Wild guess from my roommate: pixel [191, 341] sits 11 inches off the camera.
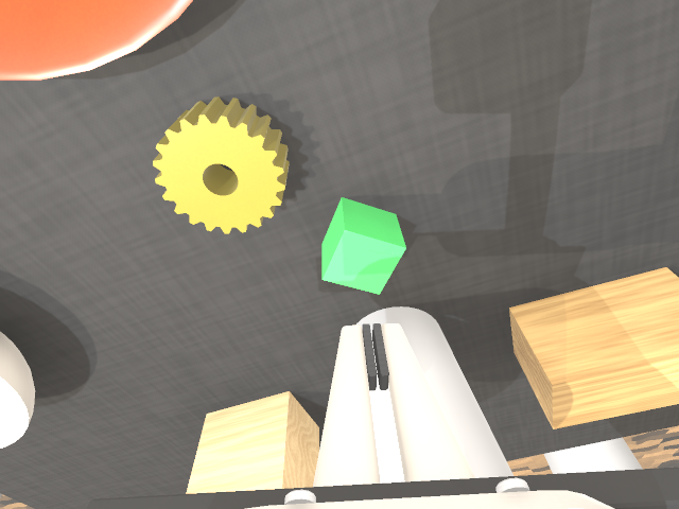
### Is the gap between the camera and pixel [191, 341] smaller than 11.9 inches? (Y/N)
Y

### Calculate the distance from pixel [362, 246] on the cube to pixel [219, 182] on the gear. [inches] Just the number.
2.1

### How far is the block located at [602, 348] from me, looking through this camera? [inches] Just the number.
6.3

